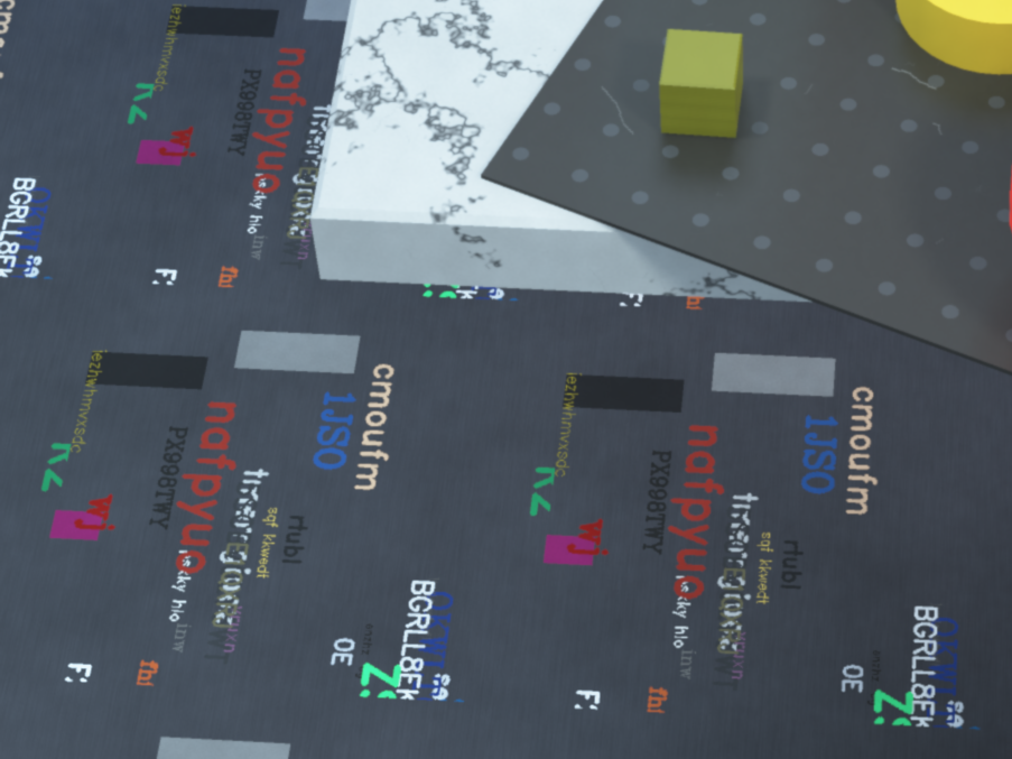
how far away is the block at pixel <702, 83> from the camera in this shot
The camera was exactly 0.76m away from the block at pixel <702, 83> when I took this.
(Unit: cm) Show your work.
Distance from the camera = 76.0 cm (as stated)
There's nothing to calculate: the depth is 76.0 cm.
